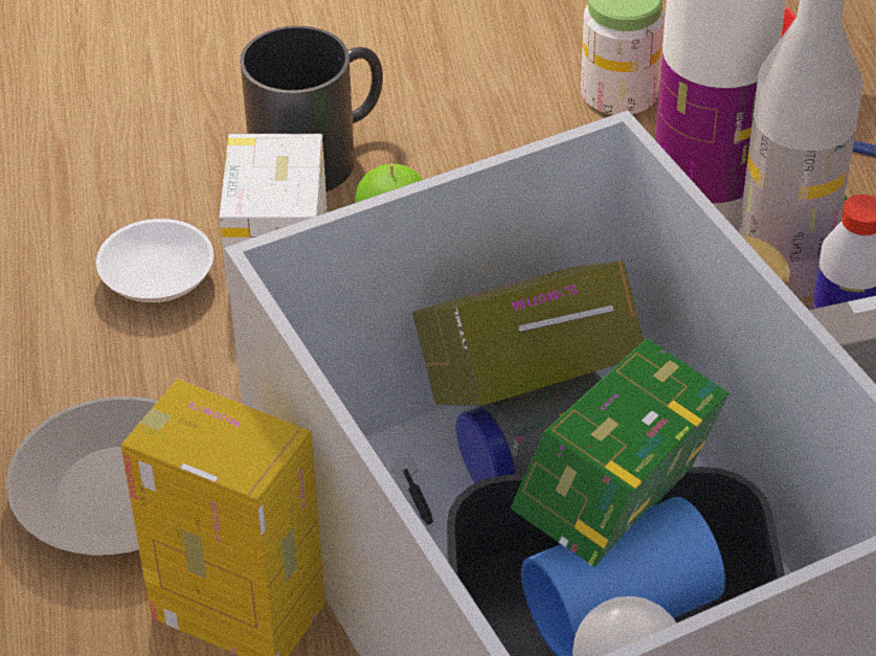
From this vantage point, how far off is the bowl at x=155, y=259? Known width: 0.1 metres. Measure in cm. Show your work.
Real span = 10.0 cm, as given
Edges: (96, 260), (211, 260)
Span in pixels = 211 - 96 = 115 px
Focal length ≈ 2120 px
Distance from the camera = focal length · real span / span in pixels = 2120 · 10.0 / 115 = 184.3 cm
